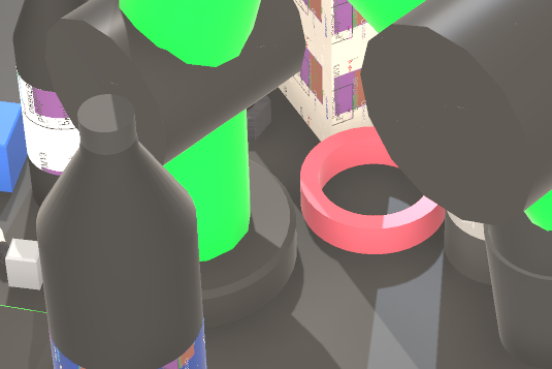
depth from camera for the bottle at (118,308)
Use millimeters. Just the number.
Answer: 1323
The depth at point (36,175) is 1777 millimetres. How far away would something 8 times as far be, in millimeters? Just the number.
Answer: 14216
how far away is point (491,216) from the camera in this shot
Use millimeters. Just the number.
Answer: 1255
